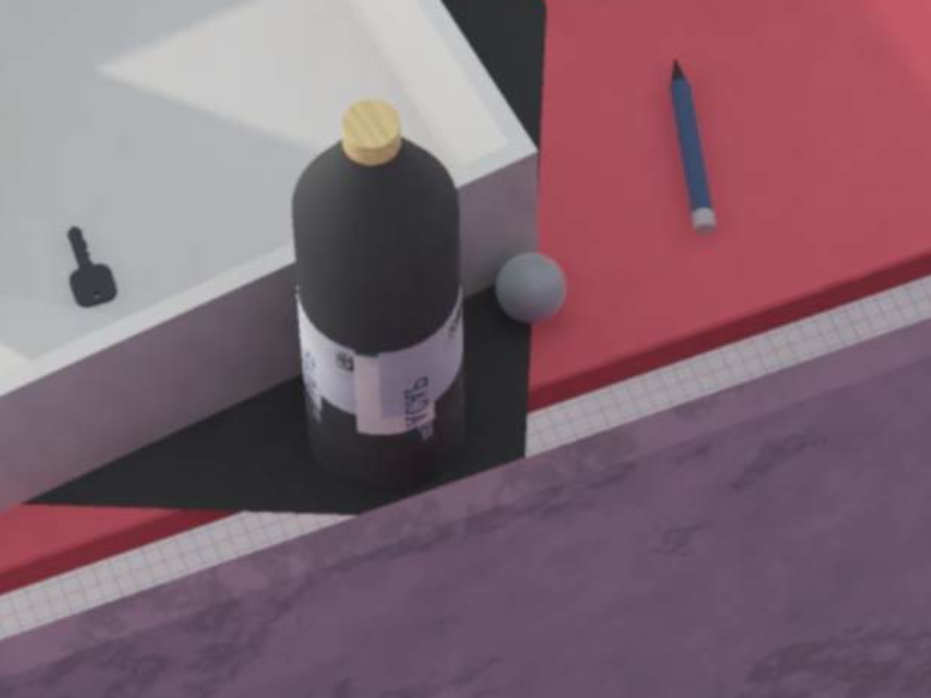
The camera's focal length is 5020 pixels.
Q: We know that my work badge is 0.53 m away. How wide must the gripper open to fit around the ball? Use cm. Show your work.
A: Distance: about 284.3 cm
Opposite edges: (497, 287), (565, 287)
Size in the image = 565 - 497 = 68 px
Actual size = distance * size in the image / focal length = 284.3 * 68 / 5020 = 3.9 cm
